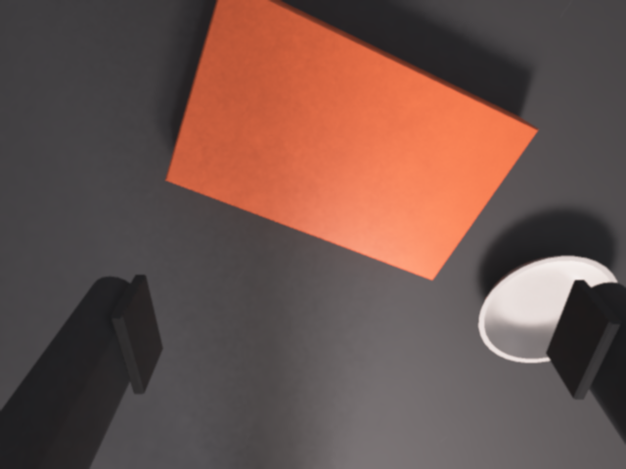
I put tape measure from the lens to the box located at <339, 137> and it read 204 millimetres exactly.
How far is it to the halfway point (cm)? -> 10.2
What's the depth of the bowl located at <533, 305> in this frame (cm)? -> 27.7
